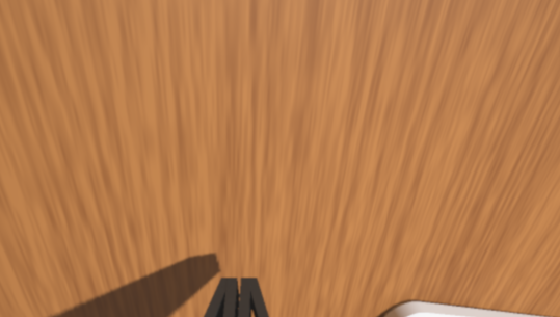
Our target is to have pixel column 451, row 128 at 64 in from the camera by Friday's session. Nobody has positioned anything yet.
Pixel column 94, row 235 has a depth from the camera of 4.6 in.
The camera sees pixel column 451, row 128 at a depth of 5.3 in.
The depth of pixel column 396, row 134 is 5.1 in.
